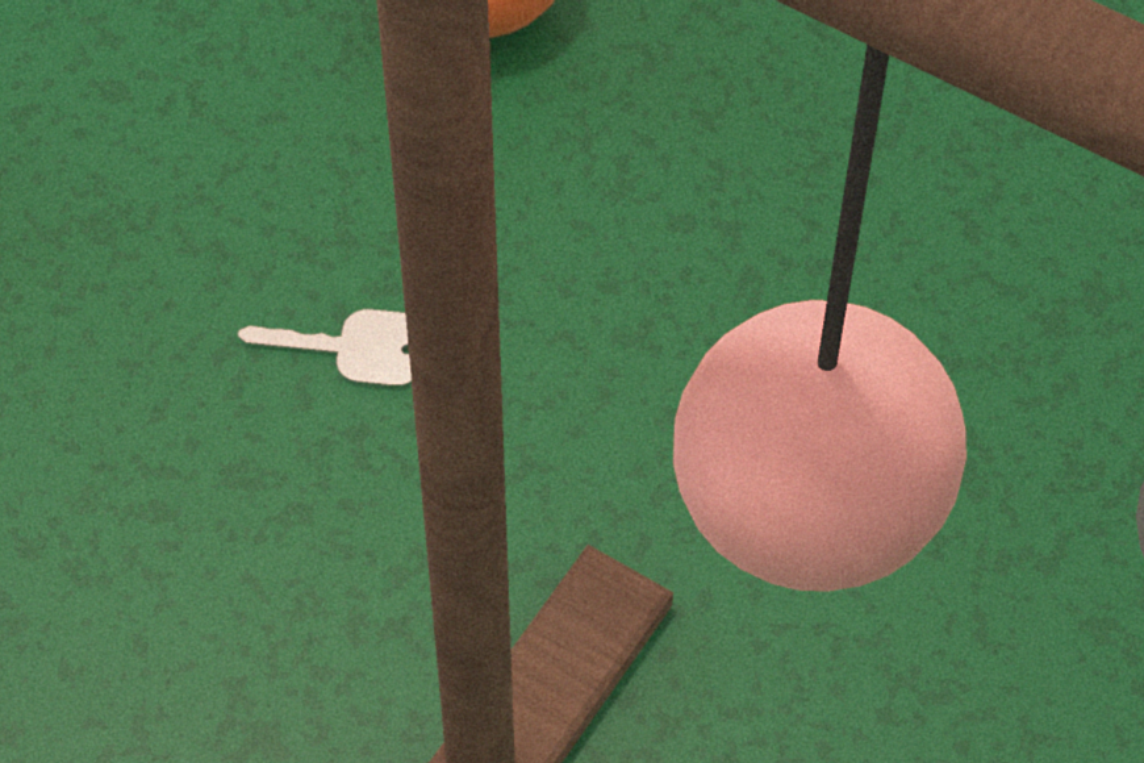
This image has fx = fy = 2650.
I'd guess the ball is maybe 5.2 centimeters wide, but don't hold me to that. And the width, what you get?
Roughly 5.4 centimeters
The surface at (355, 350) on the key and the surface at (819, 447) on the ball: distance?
Roughly 37.7 centimeters
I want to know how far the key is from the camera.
Roughly 83.7 centimeters
